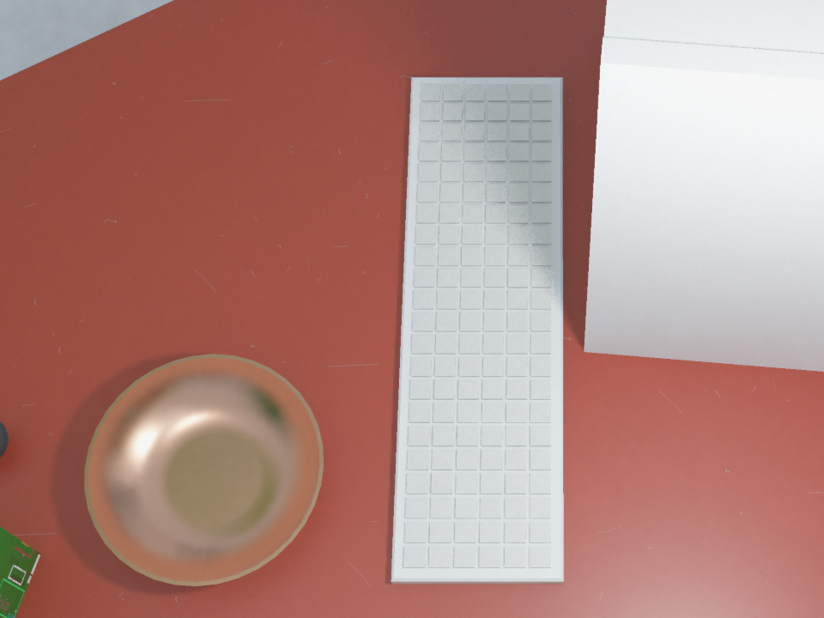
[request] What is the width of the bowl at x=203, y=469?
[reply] 18 cm.
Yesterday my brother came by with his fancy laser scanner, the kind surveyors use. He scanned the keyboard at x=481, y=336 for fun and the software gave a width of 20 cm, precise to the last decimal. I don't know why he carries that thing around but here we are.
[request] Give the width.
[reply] 20 cm.
